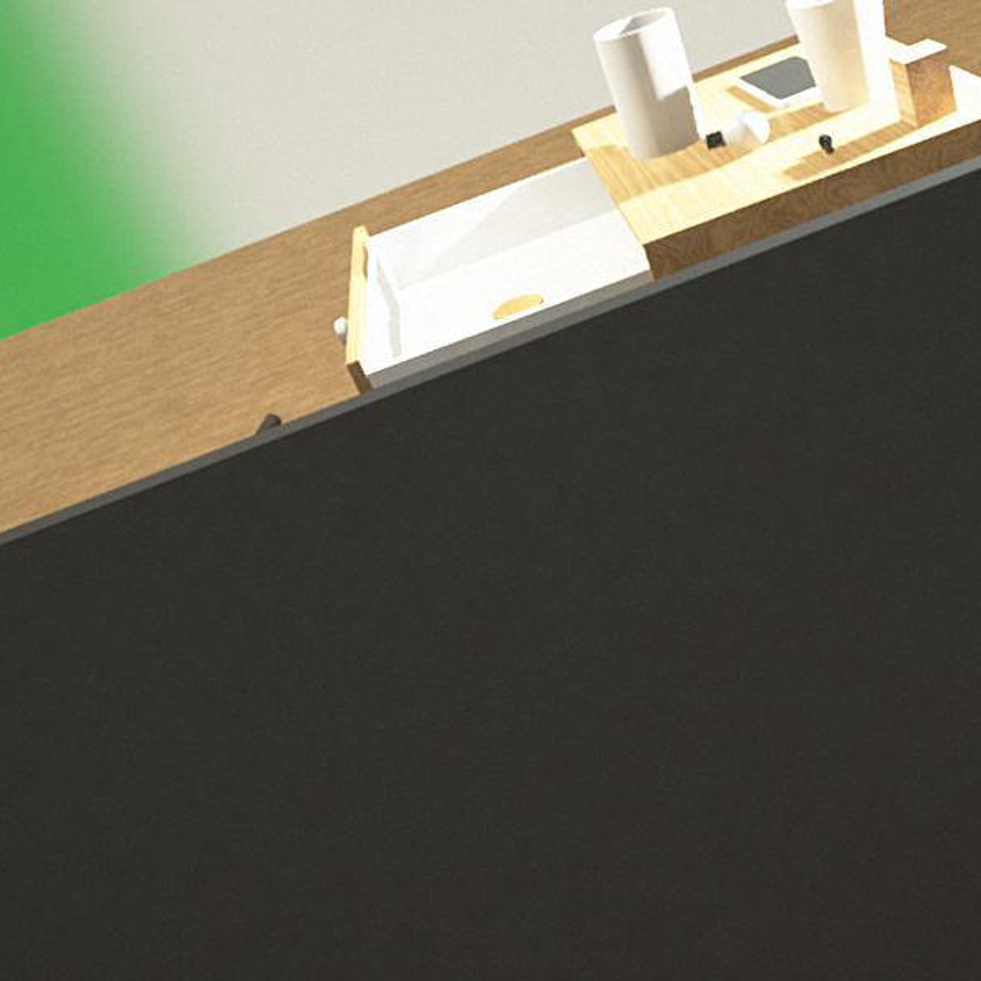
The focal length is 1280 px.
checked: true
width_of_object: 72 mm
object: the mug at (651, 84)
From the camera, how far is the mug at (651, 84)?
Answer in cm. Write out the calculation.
Actual size = 7.2 cm (your figure)
Endpoints: (614, 96), (689, 73)
Size in the image = sqrt((689 - 614)^2 + (96 - 73)^2) = 78 px
Distance from the camera = focal length * actual size / size in the image = 1280 * 7.2 / 78 = 118.2 cm
